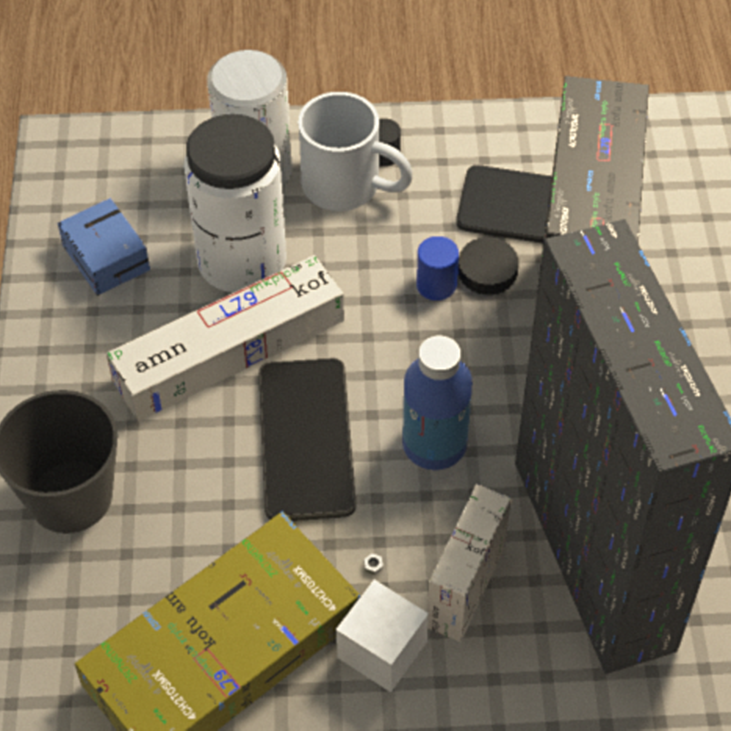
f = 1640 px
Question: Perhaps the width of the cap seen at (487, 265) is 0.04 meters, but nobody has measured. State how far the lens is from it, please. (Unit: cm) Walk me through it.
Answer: Physical size ≈ 5.0 cm
Opposite edges: (458, 262), (517, 269)
Apparent size = sqrt((517 - 458)^2 + (269 - 262)^2) = 59 px
Distance = focal length * physical size / apparent size = 1640 * 5.0 / 59 = 139.0 cm
